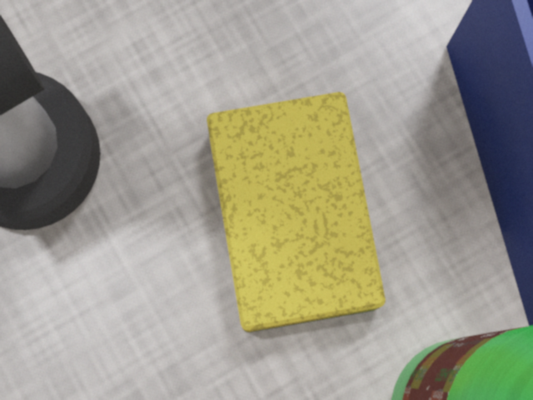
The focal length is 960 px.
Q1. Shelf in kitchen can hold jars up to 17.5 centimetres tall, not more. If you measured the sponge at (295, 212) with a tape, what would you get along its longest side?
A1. Roughly 11.4 centimetres at its longest.

